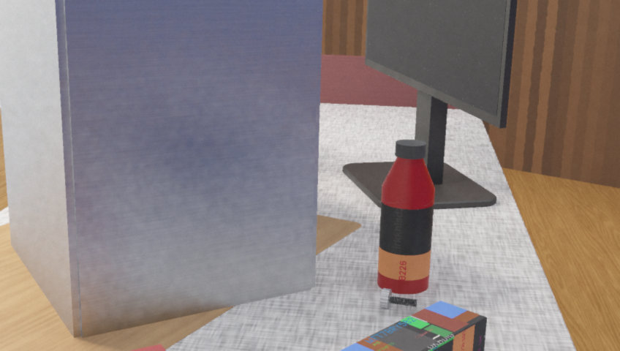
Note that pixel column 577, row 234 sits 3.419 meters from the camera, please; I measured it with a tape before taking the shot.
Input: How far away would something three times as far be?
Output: 10.257 meters
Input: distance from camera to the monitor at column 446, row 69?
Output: 1.06 meters
